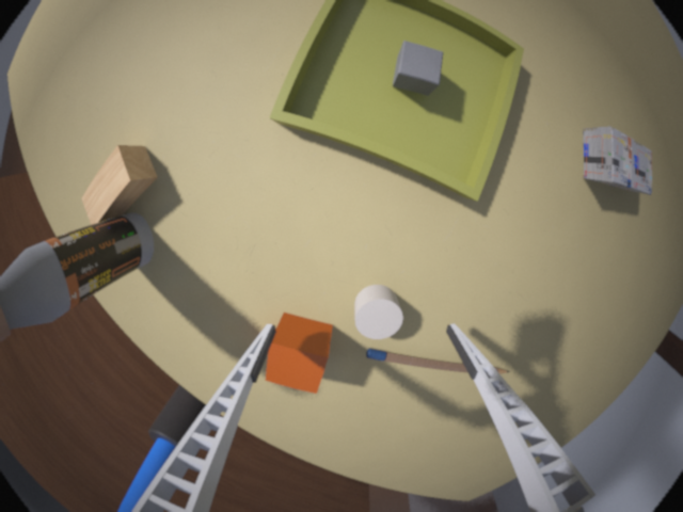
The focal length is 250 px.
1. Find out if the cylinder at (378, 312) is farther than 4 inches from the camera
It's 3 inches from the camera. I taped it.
no
